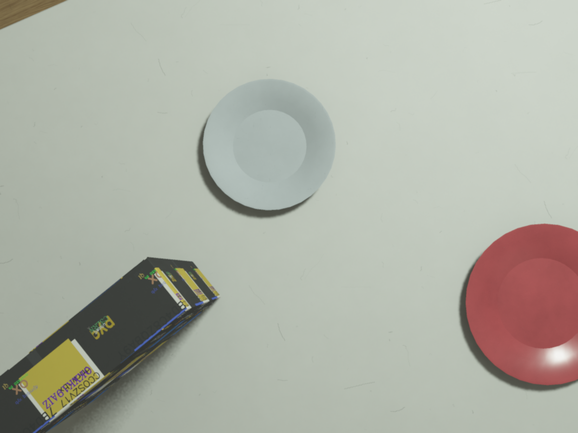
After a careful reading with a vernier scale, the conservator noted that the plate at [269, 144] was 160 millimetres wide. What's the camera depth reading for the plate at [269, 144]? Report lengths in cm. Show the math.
Physical span = 16.0 cm (given)
Endpoints: (210, 115), (328, 173)
Span in pixels = sqrt((328 - 210)^2 + (173 - 115)^2) = 131 px
Focal length ≈ 730 px
Distance from the camera = focal length * physical span / span in pixels = 730 * 16.0 / 131 = 89.2 cm
